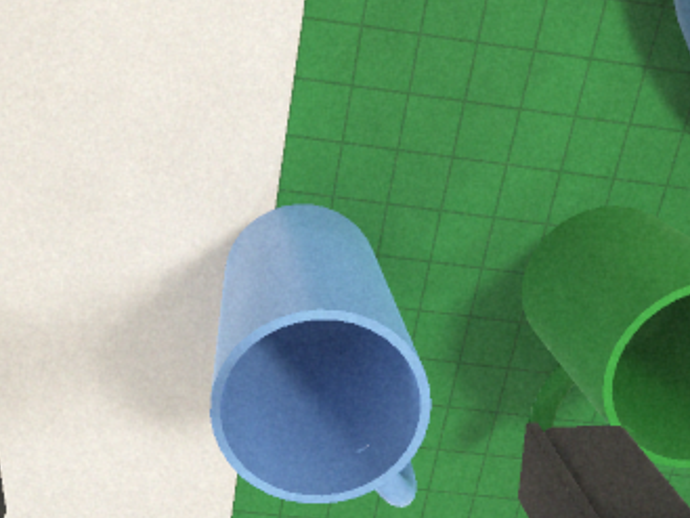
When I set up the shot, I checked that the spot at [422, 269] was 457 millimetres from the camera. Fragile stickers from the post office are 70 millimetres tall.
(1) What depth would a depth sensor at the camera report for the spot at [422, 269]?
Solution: 457 millimetres
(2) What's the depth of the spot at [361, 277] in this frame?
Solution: about 344 millimetres
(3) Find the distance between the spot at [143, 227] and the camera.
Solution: about 431 millimetres
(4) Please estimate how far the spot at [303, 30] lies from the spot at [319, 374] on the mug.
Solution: about 183 millimetres
